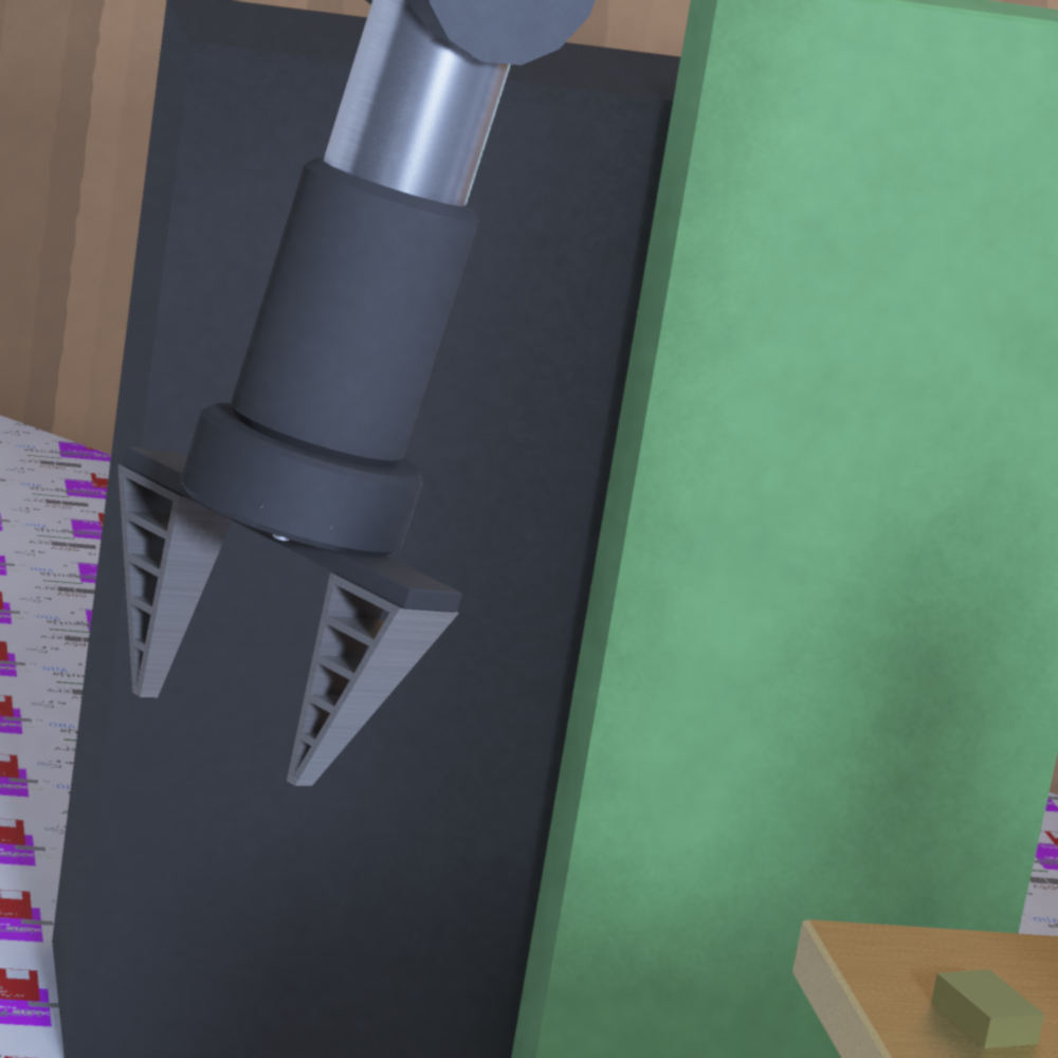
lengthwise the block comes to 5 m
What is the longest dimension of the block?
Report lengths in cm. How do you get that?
5 m can't be right, so I'll go by the picture.
Distance ~ 137.7 cm
Endpoints: (942, 972), (1030, 1044)
Span in pixels = sqrt((1030 - 942)**2 + (1044 - 972)**2) = 114 px
Focal length ~ 3280 px
True span = distance * span in pixels / focal length = 137.7 * 114 / 3280 = 4.8 cm
